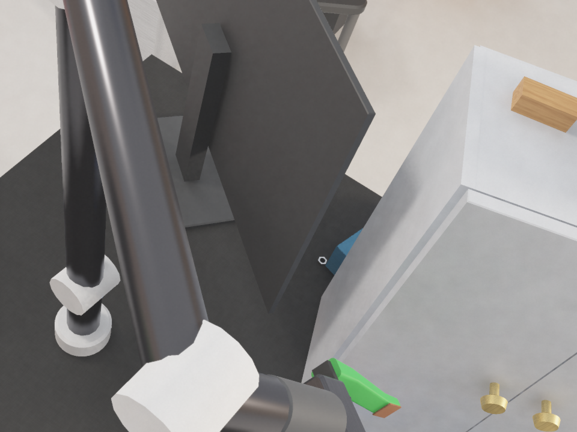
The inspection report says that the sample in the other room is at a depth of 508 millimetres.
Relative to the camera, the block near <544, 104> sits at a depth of 604 millimetres.
